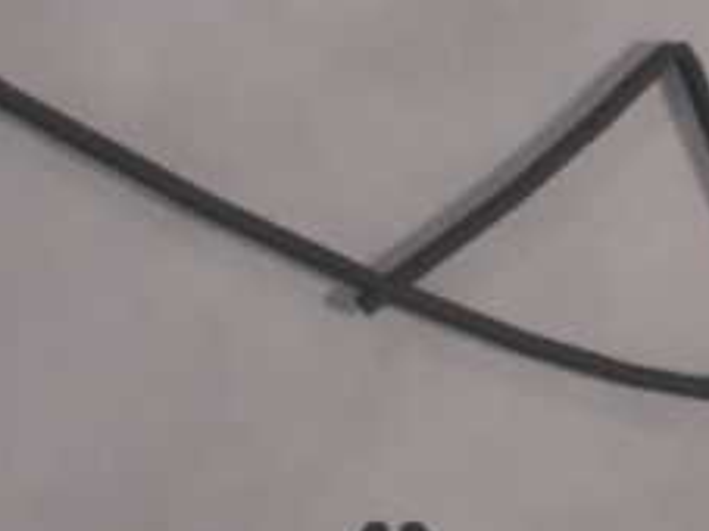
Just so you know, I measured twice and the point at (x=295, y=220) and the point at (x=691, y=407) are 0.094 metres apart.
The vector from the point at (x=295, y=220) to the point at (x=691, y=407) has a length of 0.094 metres.
